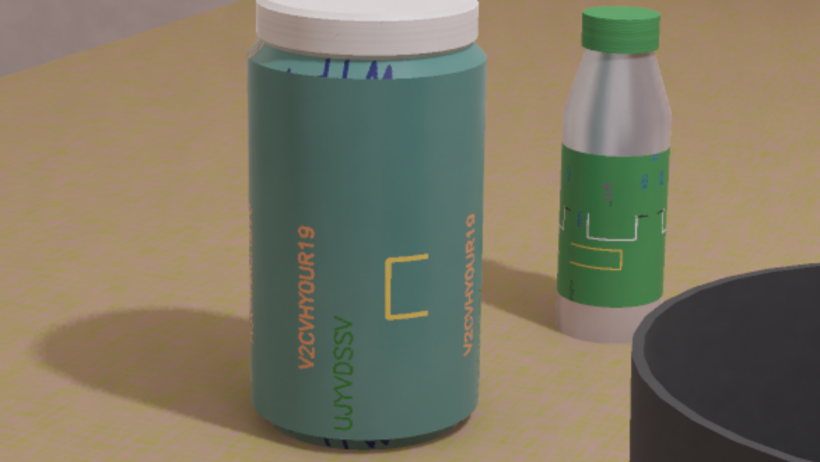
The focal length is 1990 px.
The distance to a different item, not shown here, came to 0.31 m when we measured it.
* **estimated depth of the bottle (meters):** 0.761
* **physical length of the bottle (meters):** 0.131
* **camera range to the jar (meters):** 0.641
